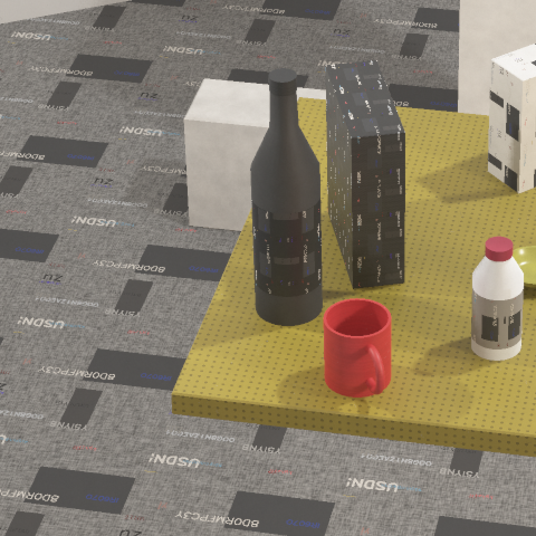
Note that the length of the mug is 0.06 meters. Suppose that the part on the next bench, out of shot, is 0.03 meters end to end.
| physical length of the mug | 0.06 meters |
